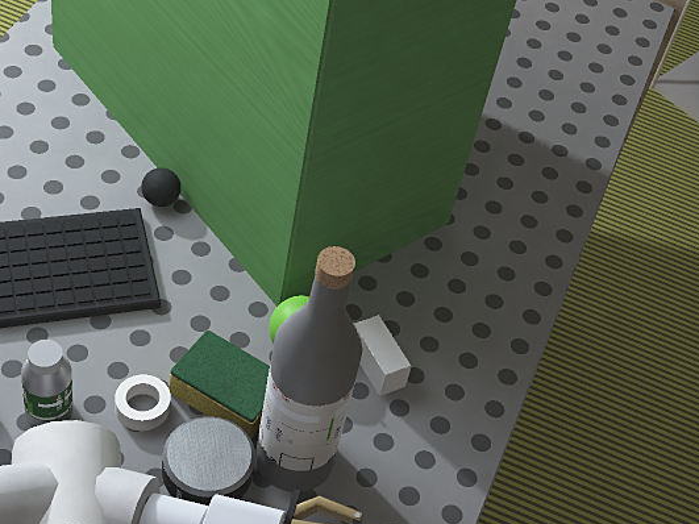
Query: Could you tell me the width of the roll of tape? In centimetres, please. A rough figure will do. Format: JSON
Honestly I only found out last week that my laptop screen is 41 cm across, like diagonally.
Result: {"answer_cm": 5}
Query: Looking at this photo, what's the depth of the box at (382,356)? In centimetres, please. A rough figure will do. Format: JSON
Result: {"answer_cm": 127}
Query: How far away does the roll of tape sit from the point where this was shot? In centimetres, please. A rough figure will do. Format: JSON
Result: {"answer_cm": 120}
